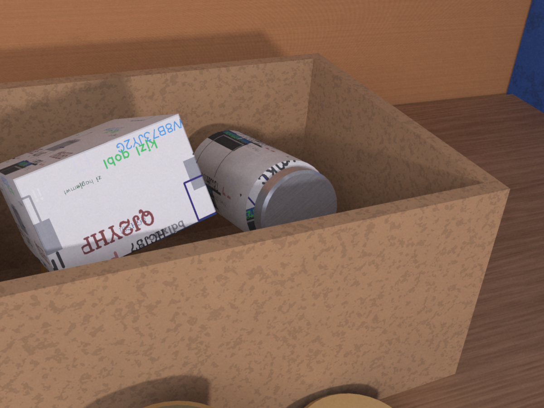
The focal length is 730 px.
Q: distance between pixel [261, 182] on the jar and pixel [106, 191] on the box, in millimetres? 138 mm.
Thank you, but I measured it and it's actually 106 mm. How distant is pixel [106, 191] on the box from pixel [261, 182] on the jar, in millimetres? 106 mm.
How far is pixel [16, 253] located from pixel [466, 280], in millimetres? 289 mm.
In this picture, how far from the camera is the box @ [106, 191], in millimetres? 318 mm.
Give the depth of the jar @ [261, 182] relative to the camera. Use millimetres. 401 mm.
